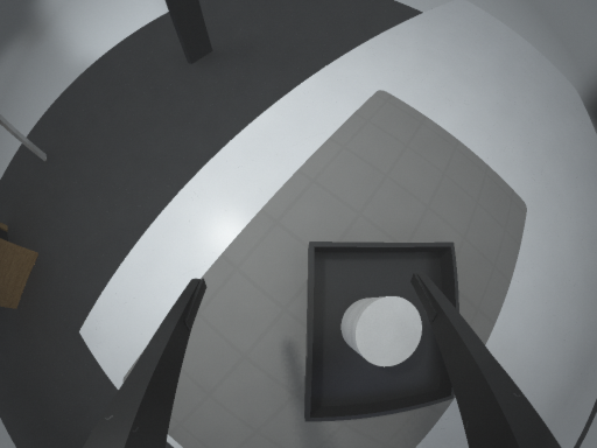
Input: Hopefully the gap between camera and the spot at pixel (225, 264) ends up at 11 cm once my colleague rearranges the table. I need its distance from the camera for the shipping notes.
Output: 19.2 cm.
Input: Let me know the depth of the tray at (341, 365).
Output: The tray at (341, 365) sits about 16.2 cm away.
